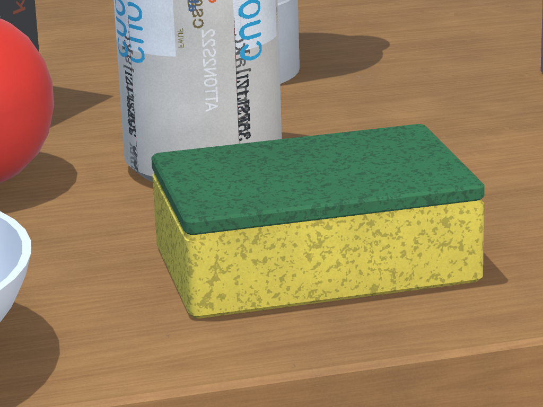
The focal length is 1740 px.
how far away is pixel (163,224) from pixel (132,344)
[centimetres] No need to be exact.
7 centimeters
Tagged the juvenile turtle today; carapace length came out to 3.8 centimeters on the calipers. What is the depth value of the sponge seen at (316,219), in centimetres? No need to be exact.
61 centimeters
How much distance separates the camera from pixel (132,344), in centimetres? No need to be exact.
60 centimeters
